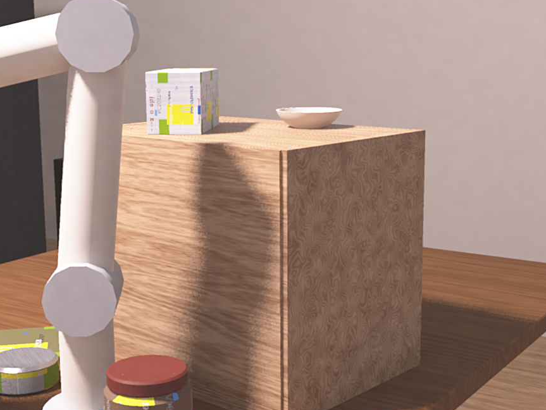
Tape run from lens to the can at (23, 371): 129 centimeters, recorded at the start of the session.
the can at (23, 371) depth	129 centimeters
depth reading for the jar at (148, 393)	97 centimeters
